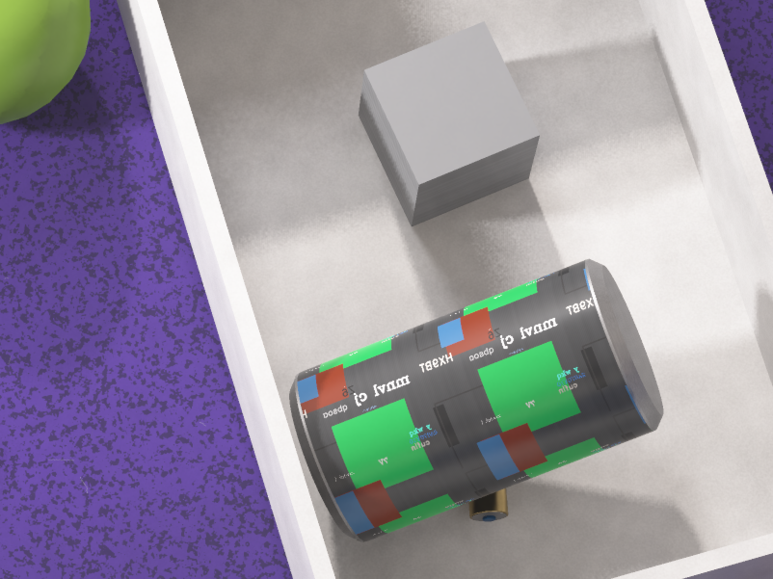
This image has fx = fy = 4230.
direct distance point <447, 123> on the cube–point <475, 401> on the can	0.12 m
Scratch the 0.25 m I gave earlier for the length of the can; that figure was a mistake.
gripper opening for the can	0.07 m
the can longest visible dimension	0.13 m
